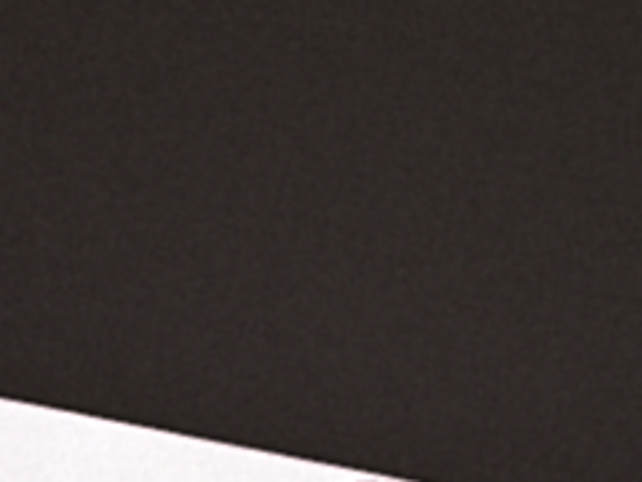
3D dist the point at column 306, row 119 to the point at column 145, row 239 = 0.28 metres
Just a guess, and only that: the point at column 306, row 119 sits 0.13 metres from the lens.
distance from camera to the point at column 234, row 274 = 1.46 metres
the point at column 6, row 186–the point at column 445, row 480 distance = 0.72 metres
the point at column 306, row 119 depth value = 1.56 metres
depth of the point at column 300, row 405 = 1.38 metres
